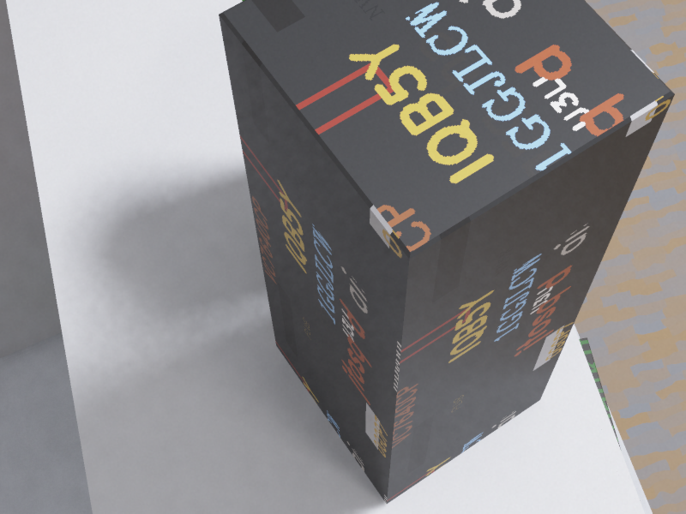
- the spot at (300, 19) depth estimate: 25 centimeters
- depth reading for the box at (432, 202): 23 centimeters
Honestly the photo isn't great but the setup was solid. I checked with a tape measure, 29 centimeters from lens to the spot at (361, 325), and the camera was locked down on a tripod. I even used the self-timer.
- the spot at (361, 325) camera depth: 29 centimeters
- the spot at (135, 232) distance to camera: 45 centimeters
